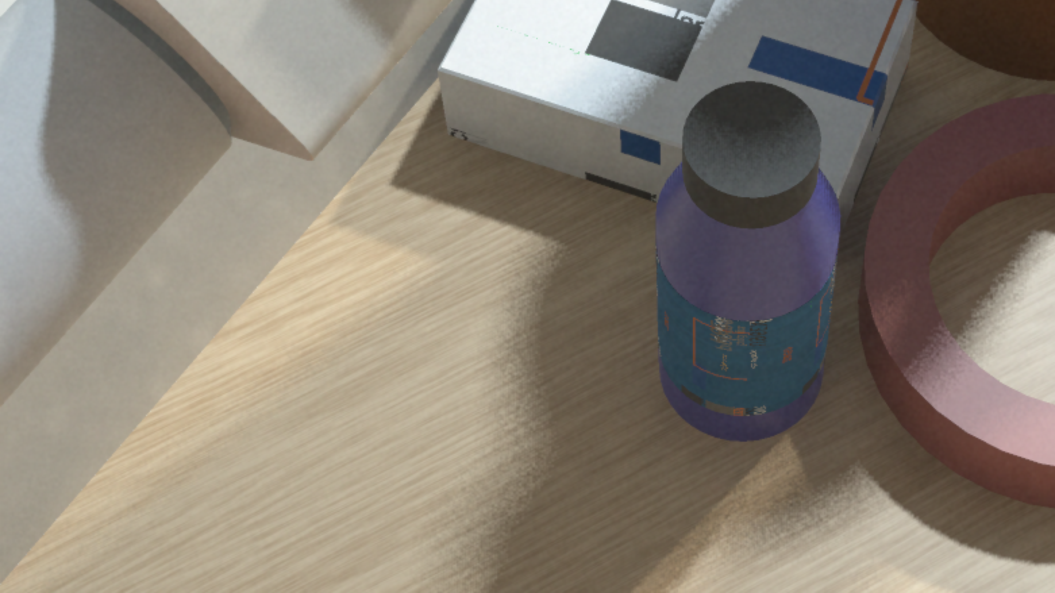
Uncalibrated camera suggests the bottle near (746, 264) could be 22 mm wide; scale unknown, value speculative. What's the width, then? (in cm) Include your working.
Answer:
Distance from the camera ≈ 50.1 cm
Edges: (657, 261), (835, 261)
Size in the image = 835 - 657 = 178 px
Focal length ≈ 2210 px
Real size = distance from the camera × size in the image / focal length = 50.1 × 178 / 2210 = 4.0 cm
